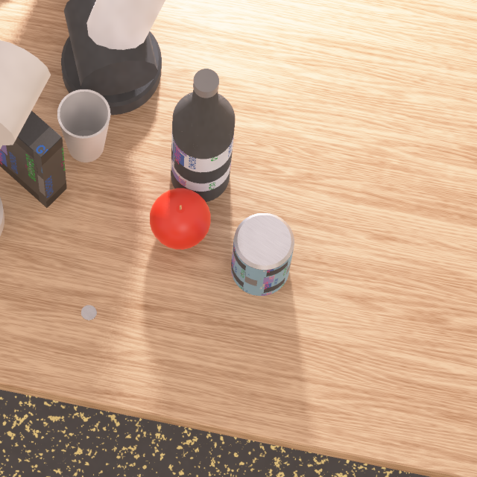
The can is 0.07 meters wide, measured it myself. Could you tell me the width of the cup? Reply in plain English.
The cup has a width of 0.06 meters.

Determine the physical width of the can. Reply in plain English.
The can measures 0.07 meters across.

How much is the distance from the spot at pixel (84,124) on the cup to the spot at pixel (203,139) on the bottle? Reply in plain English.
Measured point to point, the spot at pixel (84,124) on the cup and the spot at pixel (203,139) on the bottle are 0.24 meters apart.

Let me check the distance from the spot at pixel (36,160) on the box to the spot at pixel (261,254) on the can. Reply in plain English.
Between the spot at pixel (36,160) on the box and the spot at pixel (261,254) on the can, the distance is 0.29 meters.

